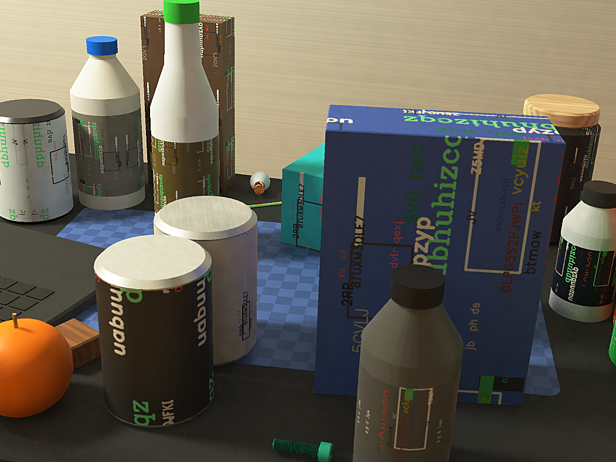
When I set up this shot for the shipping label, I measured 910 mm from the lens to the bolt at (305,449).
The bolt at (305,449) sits 910 mm from the camera.
